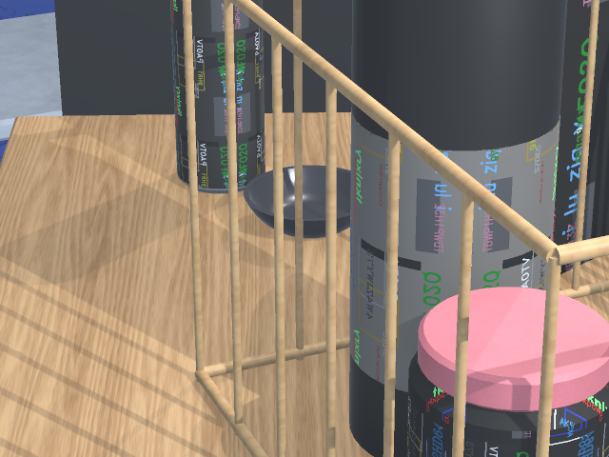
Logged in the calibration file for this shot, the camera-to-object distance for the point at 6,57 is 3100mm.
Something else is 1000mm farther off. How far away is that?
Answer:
4100mm
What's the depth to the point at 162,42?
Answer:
1747mm
